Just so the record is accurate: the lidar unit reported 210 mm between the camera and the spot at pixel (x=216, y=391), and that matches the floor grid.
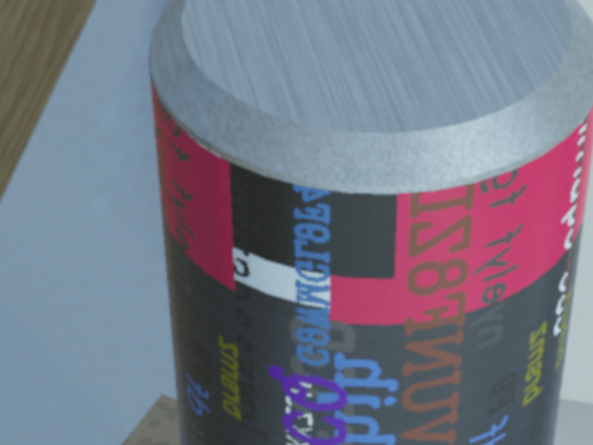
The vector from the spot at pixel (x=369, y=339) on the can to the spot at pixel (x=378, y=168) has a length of 24 mm.
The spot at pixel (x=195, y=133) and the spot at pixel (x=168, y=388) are 391 mm apart.
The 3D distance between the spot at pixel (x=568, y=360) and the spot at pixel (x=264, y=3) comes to 373 mm.
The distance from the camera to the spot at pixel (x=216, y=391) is 210 mm.
